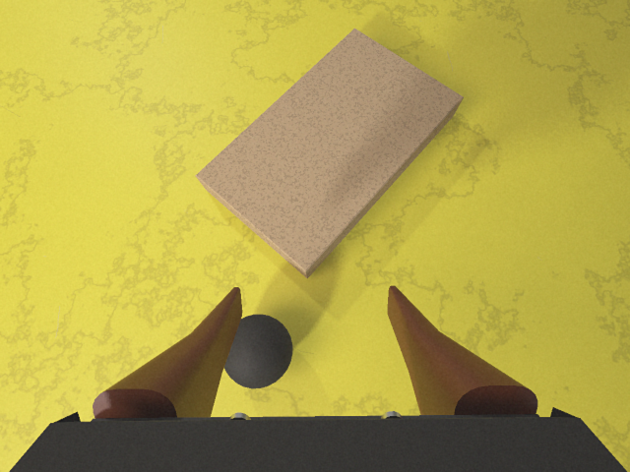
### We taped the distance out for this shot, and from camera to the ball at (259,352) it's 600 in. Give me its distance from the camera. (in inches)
I think there's been a mix-up: it looks like 6.9 in, not 600 in.

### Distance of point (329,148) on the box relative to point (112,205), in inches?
Around 6.3 in, point to point.

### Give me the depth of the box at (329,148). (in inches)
That's 9 in.

